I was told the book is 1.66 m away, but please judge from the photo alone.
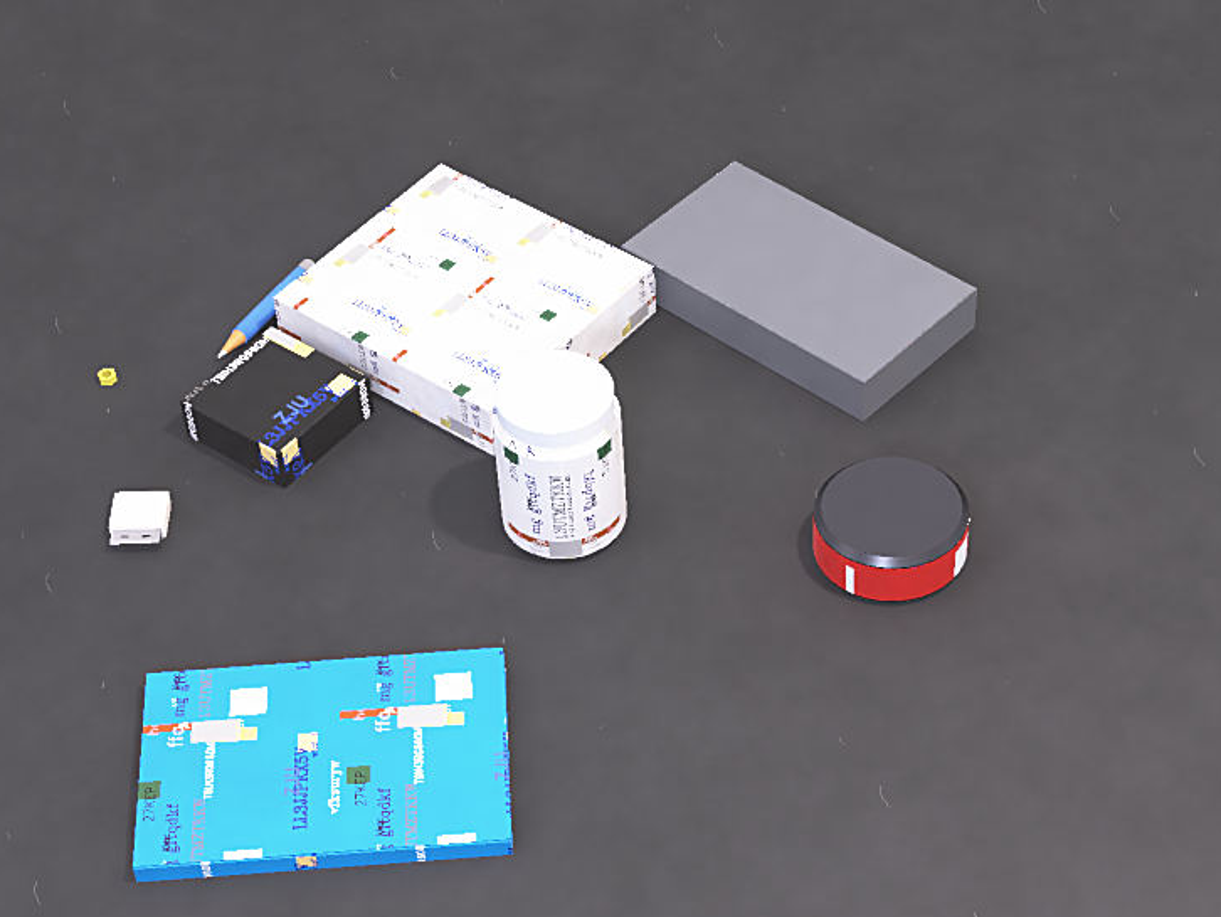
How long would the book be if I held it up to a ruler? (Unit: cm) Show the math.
Distance ≈ 146.3 cm
Endpoints: (140, 778), (507, 750)
Apparent span = √((507 − 140)² + (778 − 750)²) = 368 px
Focal length ≈ 2810 px
Real span = distance × apparent span ÷ focal length = 146.3 × 368 ÷ 2810 = 19.2 cm
